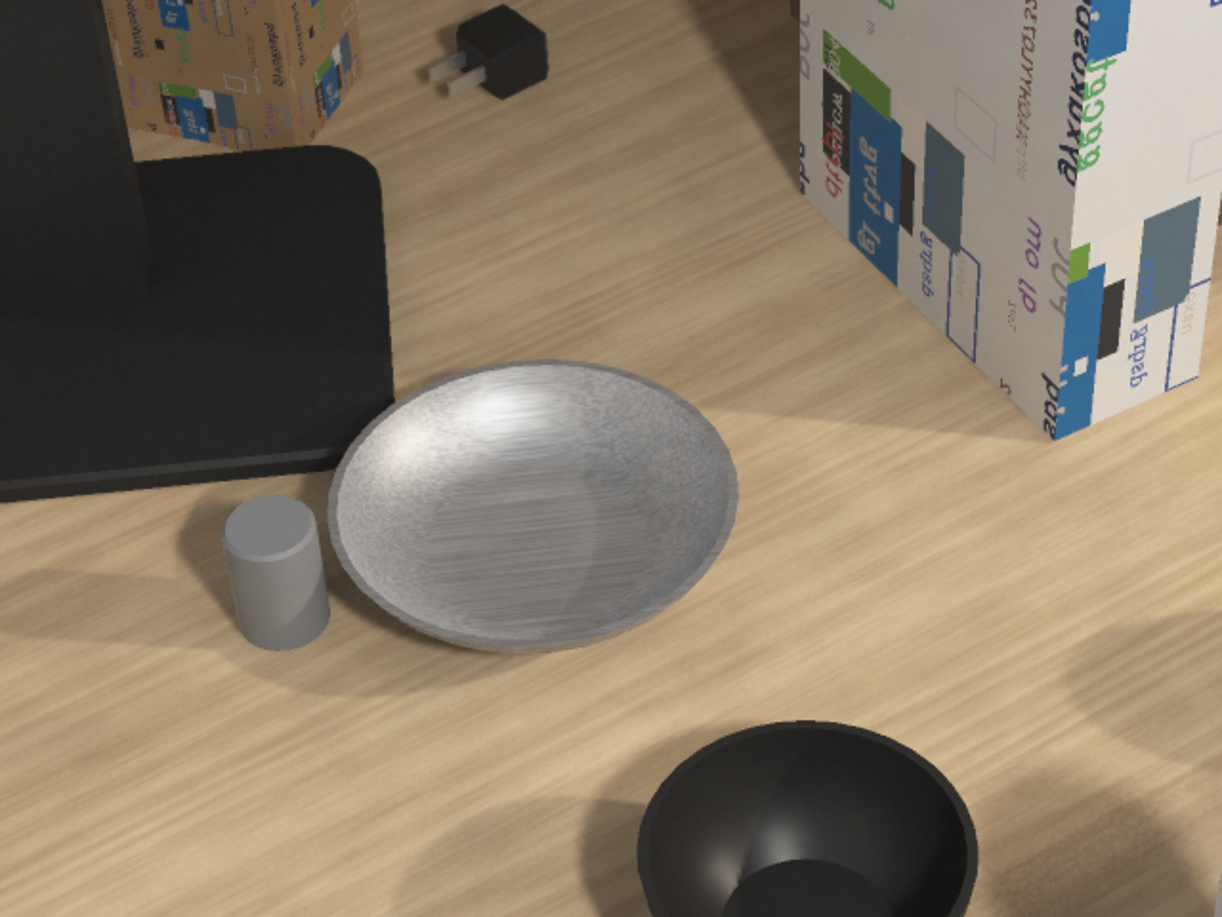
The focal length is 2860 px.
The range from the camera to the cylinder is 0.86 metres.
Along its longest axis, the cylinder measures 0.05 metres.
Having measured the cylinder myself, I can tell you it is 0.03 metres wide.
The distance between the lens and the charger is 1.14 metres.
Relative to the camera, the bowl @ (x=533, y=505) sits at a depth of 0.98 metres.
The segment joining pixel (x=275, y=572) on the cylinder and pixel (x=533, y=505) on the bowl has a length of 0.11 metres.
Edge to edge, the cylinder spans 0.03 metres.
